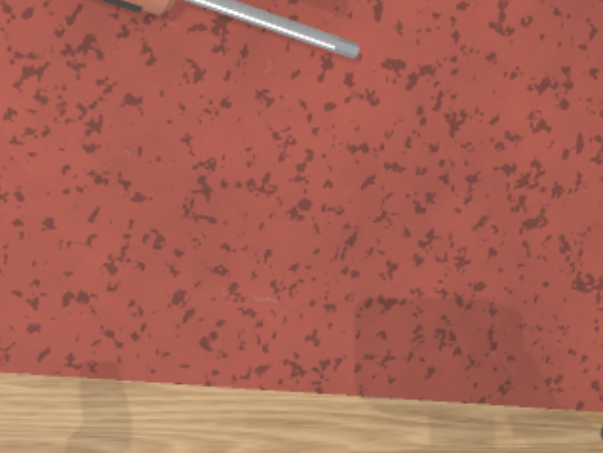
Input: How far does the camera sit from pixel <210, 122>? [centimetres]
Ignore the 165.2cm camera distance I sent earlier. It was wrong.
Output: It's about 35.8cm away.
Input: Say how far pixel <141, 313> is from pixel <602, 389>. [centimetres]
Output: Just about 22.9cm.
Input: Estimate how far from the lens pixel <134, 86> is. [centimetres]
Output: Around 34.4cm.
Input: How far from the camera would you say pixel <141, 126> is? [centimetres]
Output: The depth is 34.9cm.
